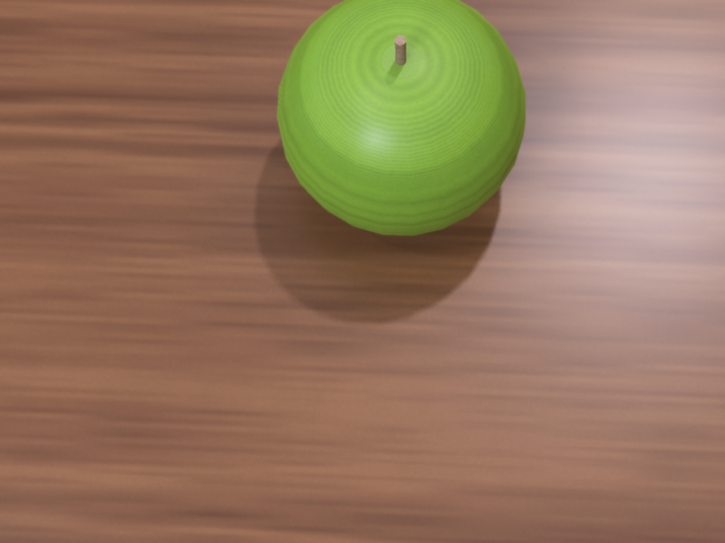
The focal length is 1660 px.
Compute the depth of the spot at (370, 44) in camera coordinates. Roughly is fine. around 15 in
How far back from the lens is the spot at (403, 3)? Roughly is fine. around 15 in
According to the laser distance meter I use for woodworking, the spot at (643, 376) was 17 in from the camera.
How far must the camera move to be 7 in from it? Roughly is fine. 10 in
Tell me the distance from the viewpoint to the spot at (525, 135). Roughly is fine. around 18 in
